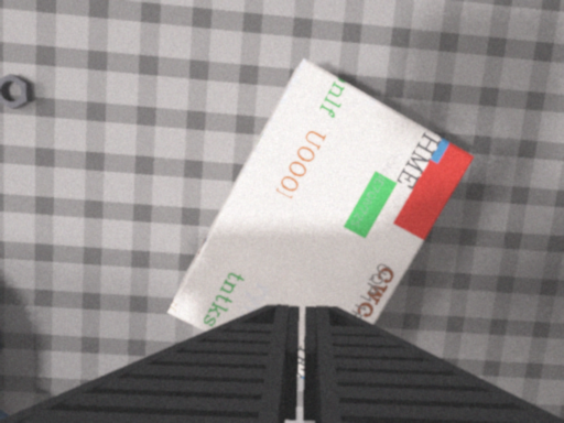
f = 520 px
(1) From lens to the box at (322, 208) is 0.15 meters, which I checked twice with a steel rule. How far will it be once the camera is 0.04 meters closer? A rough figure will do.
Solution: It works out to 0.11 meters.
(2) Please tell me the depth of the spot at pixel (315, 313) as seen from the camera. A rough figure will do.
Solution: Depth: 0.09 meters.
